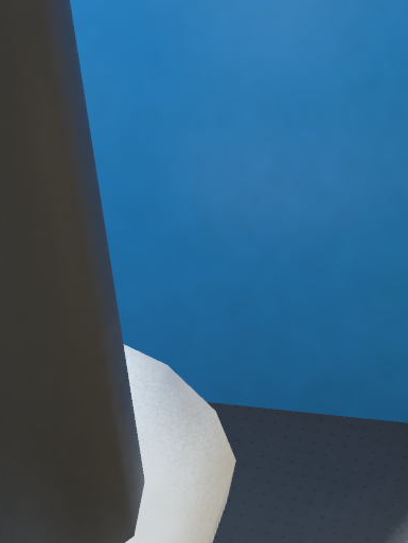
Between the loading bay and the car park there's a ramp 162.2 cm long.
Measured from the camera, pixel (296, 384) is 61.6 cm away.
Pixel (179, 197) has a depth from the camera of 55.5 cm.
